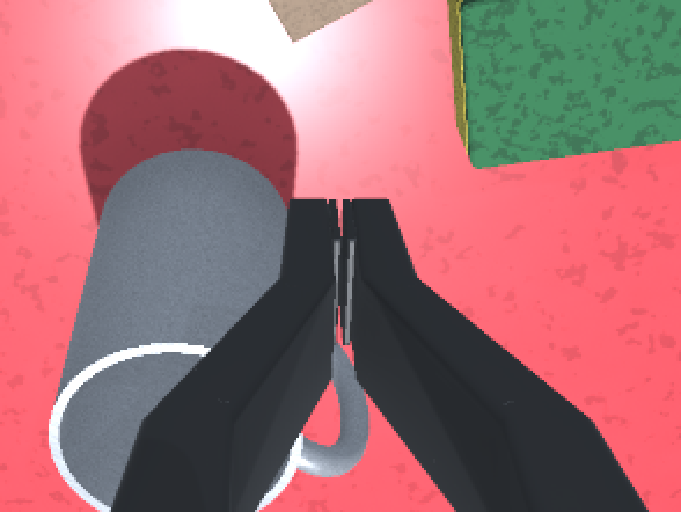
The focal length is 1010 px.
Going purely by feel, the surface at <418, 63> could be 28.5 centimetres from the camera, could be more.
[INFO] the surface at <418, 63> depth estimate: 35.6 centimetres.
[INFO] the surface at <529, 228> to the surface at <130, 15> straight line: 17.3 centimetres.
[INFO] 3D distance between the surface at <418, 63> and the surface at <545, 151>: 5.4 centimetres.
